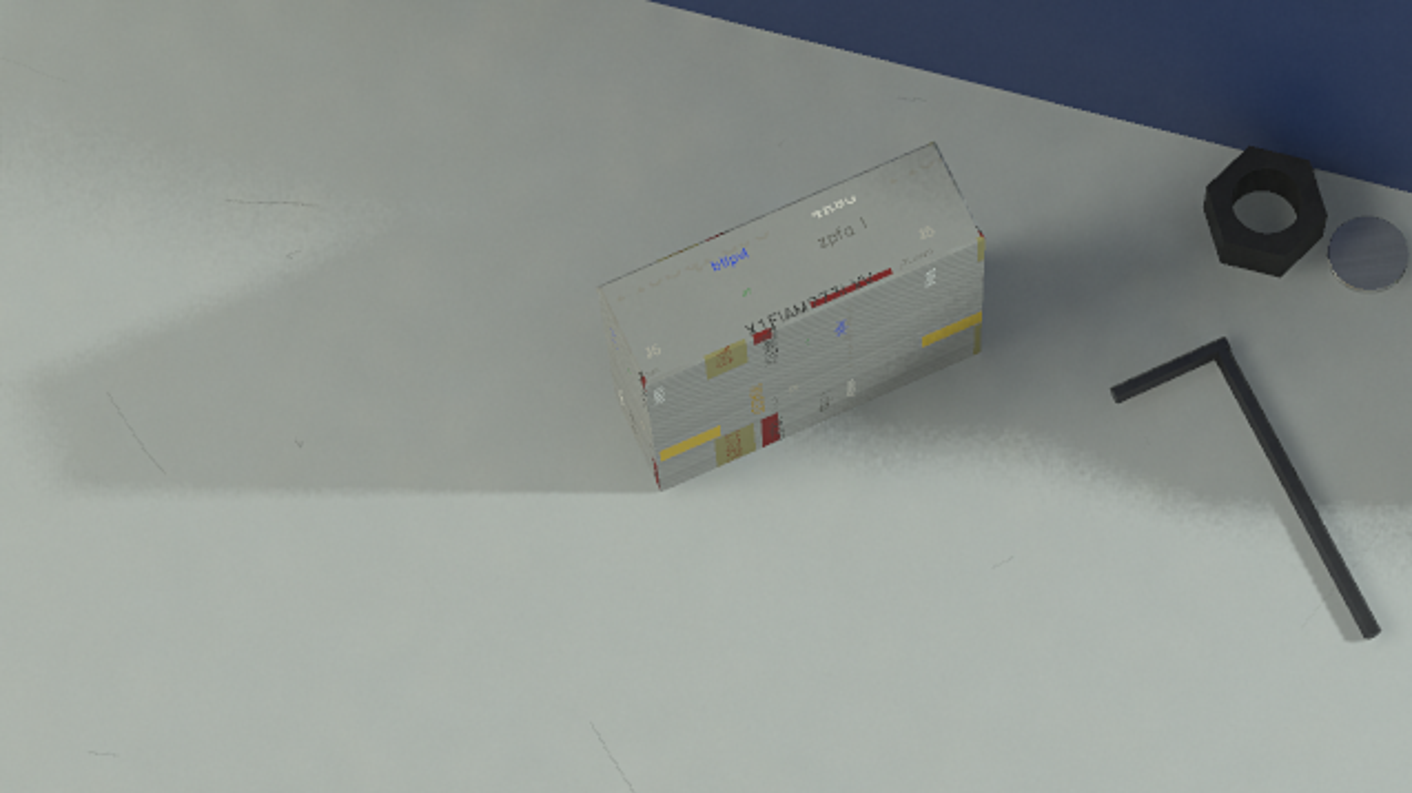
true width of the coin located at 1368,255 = 1.9 cm
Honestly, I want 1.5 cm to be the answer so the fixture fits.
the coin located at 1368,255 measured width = 1.9 cm
